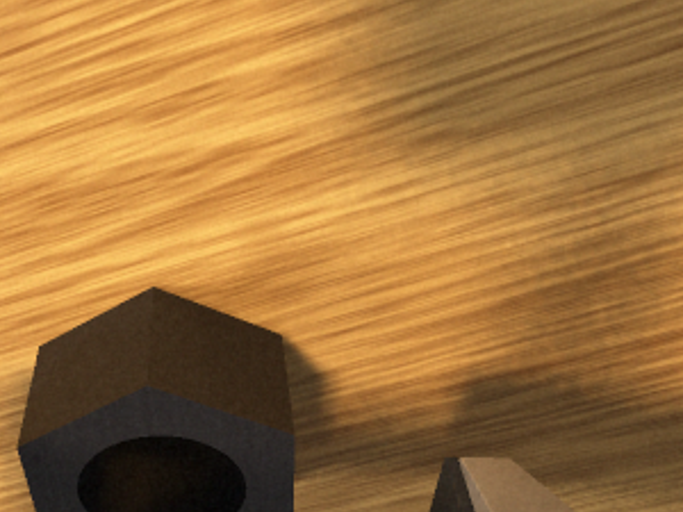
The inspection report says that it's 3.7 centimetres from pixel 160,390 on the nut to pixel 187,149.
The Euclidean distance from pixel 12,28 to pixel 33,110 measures 1.3 centimetres.
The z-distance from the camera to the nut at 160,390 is 11.8 centimetres.
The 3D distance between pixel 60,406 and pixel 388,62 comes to 7.4 centimetres.
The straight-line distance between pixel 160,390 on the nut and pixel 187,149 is 3.7 centimetres.
